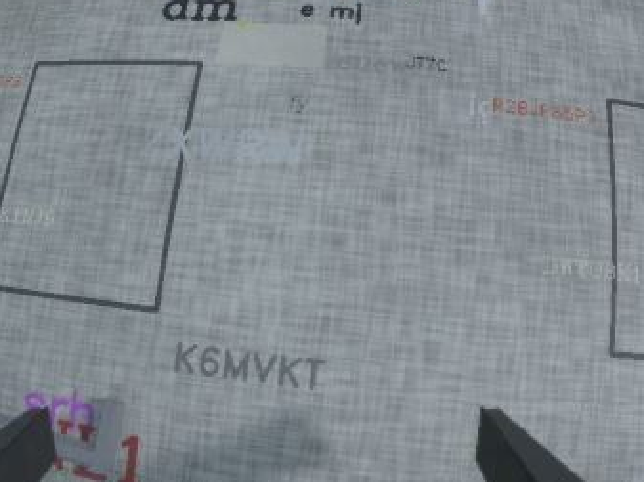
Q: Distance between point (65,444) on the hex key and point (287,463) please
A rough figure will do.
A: About 3 inches
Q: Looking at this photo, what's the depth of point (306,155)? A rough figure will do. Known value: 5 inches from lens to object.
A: 5 inches
